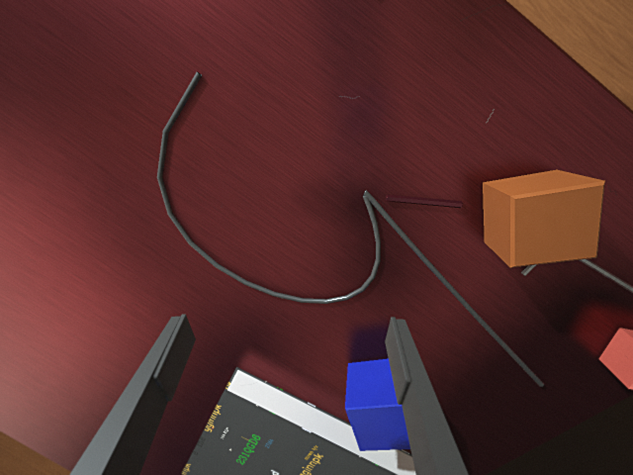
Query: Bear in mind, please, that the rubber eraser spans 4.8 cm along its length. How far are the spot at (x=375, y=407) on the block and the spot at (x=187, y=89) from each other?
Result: 22.8 cm
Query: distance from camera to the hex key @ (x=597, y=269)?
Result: 17.4 cm
